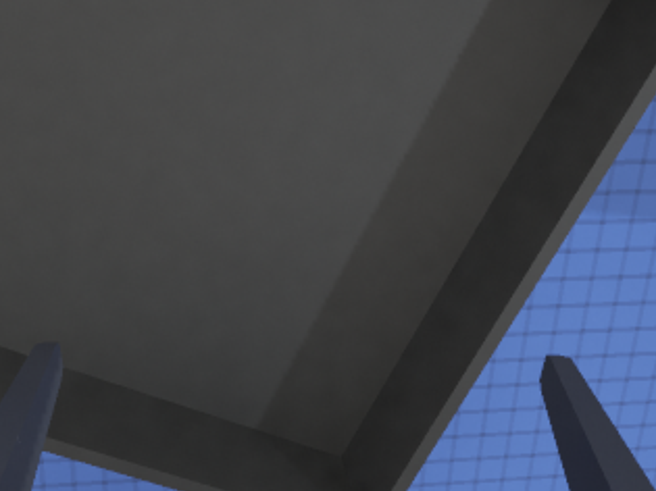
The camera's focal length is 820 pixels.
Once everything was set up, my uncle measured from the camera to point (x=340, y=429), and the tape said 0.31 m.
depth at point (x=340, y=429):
0.31 m
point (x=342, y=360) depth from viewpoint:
0.298 m
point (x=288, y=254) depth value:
0.276 m
